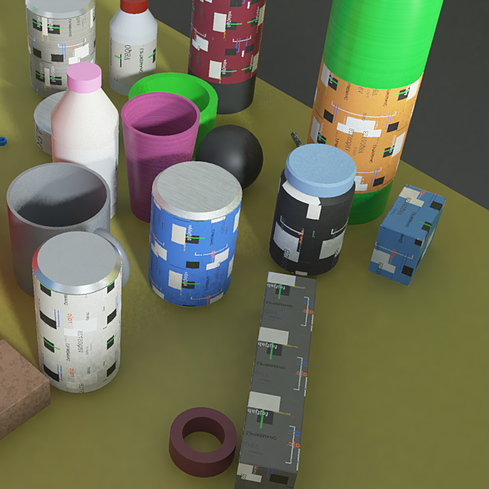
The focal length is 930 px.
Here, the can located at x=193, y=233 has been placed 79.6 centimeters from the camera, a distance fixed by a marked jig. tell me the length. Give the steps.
Distance from the camera ≈ 79.6 cm (your figure)
Edge pixels: (191, 307), (198, 161)
Apparent size = √((198 − 191)² + (307 − 161)²) = 146 px
Physical size = distance from the camera × apparent size ÷ focal length = 79.6 × 146 ÷ 930 = 12.5 cm
